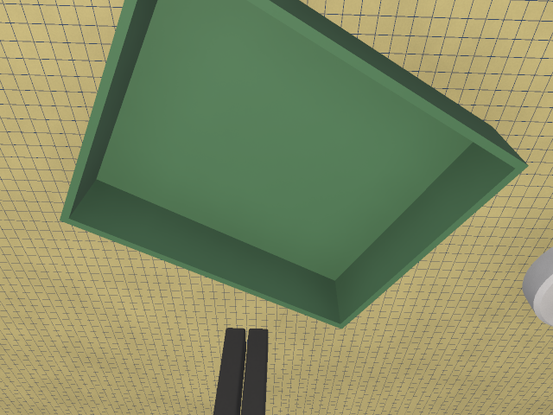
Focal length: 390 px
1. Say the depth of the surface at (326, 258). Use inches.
~11 inches
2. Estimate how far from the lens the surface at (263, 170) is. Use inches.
~9.3 inches
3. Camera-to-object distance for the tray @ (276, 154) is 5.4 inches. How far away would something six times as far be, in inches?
32.4 inches
